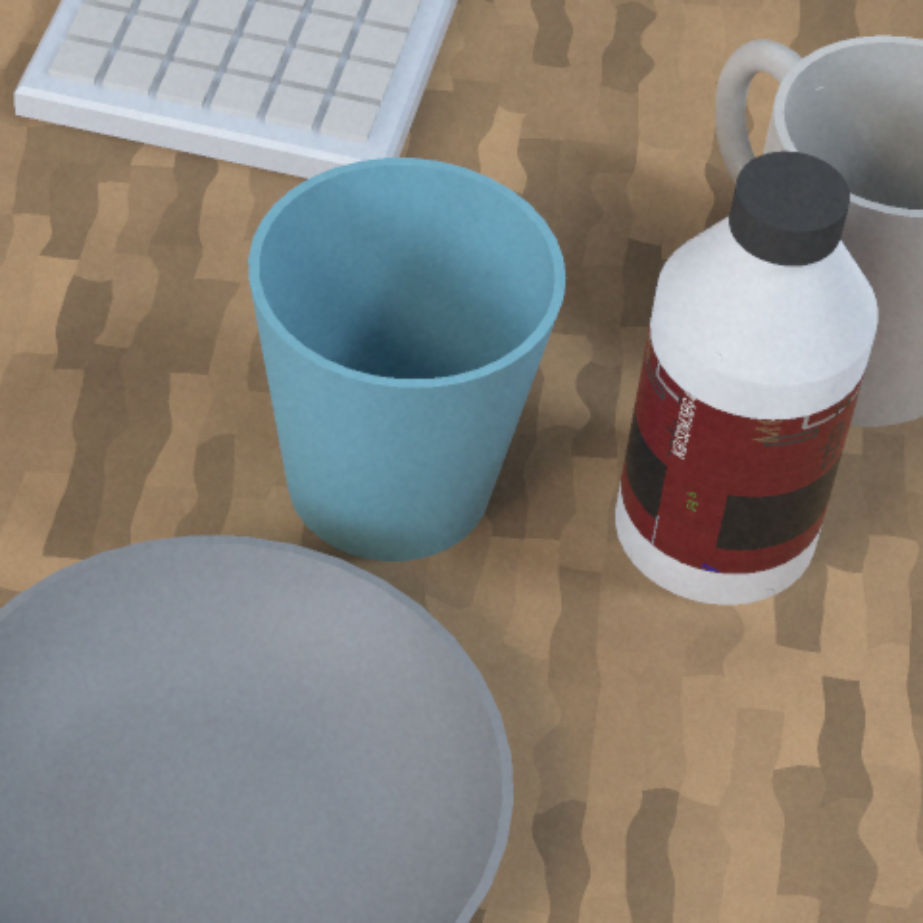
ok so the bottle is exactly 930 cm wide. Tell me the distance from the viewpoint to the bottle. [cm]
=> 74.2 cm
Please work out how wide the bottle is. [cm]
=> It looks closer to 5.9 cm, so I'd double-check that 930 cm.
